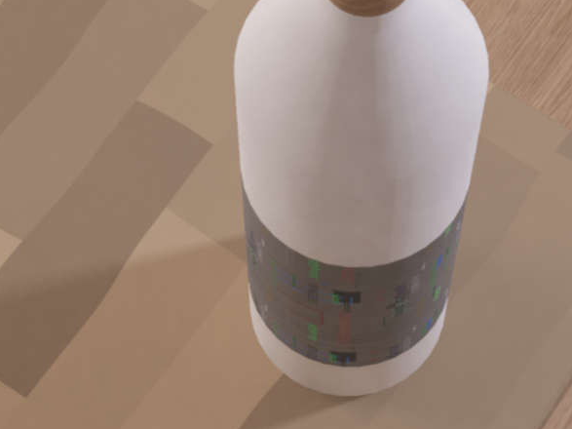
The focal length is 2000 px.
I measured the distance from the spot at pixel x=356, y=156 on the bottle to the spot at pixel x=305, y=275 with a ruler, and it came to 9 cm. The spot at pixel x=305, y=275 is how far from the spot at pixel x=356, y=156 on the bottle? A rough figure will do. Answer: 9 cm
